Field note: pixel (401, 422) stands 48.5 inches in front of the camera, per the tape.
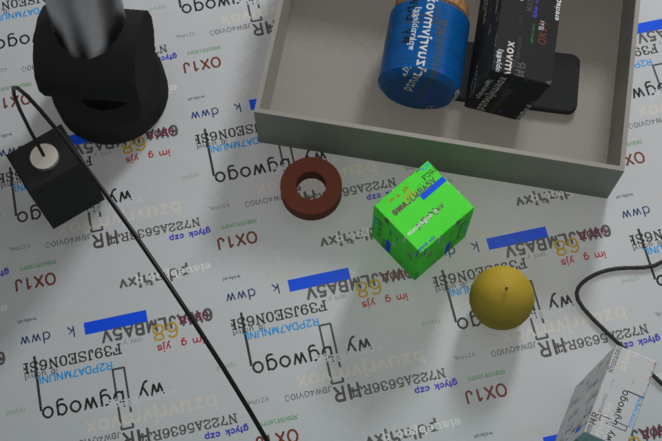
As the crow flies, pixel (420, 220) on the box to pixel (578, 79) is 12.3 inches.
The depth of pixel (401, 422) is 48.5 inches.
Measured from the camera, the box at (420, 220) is 47.7 inches away.
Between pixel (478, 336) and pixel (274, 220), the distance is 10.8 inches.
